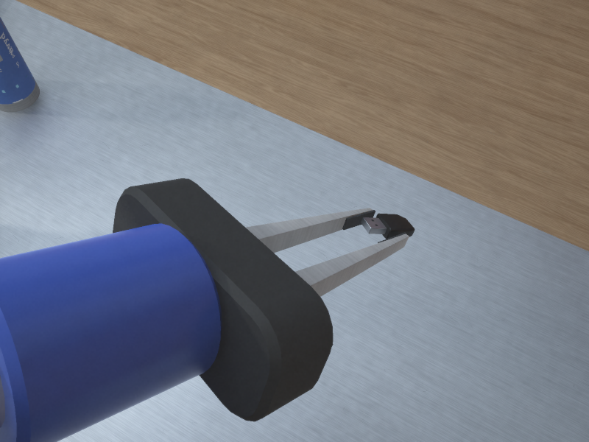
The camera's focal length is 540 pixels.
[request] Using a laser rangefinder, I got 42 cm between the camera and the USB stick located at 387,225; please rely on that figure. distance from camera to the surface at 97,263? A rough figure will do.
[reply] 24 cm
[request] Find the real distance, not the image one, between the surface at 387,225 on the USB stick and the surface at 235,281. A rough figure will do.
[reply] 19 cm
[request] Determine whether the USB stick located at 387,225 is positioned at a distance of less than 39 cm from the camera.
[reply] No
